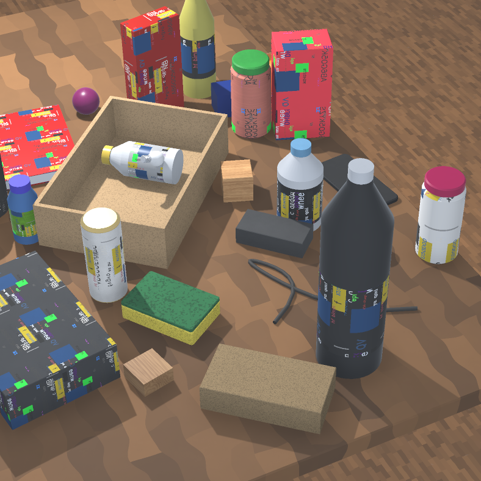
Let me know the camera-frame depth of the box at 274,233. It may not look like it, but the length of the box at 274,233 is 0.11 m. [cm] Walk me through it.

Real size = 11.0 cm (as stated)
Edges: (238, 224), (311, 242)
Size in pixels = √((311 - 238)² + (242 - 224)²) = 75 px
Focal length ≈ 1140 px
Depth = focal length × real size / size in pixels = 1140 × 11.0 / 75 = 167.2 cm
